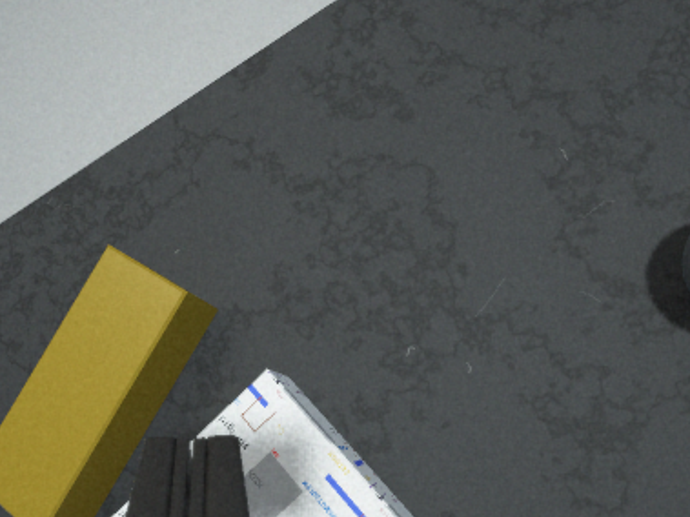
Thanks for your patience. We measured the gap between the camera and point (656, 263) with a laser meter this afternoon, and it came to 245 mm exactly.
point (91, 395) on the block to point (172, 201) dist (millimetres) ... 103
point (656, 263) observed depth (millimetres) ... 245
